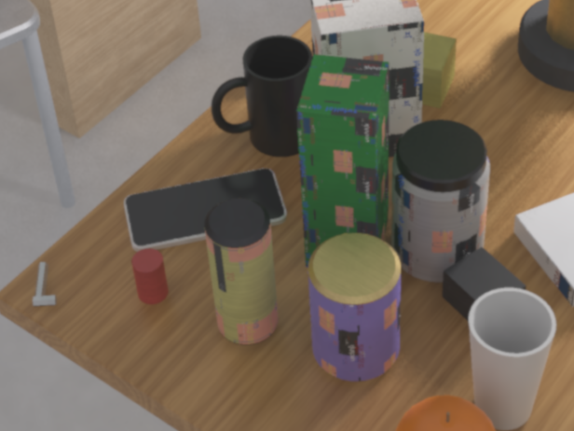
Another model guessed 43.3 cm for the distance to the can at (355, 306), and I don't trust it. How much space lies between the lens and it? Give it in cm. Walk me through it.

Physical size ≈ 7.1 cm
Opposite edges: (310, 307), (399, 307)
Size in pixels = 399 − 310 = 89 px
Focal length ≈ 1340 px
Depth = focal length × physical size ÷ size in pixels = 1340 × 7.1 ÷ 89 = 106.9 cm
